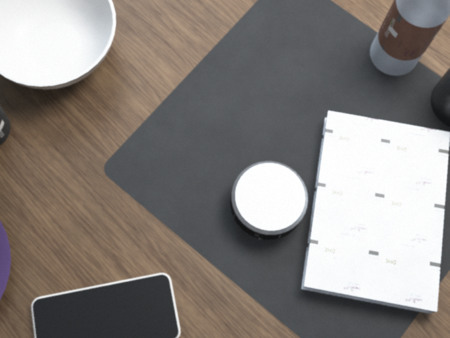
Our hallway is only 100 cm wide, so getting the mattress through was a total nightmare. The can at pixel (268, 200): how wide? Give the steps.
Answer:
Distance ≈ 73.8 cm
Edge pixels: (230, 200), (307, 200)
Apparent size = 307 - 230 = 77 px
Focal length ≈ 670 px
Actual size = distance × apparent size / focal length = 73.8 × 77 / 670 = 8.5 cm
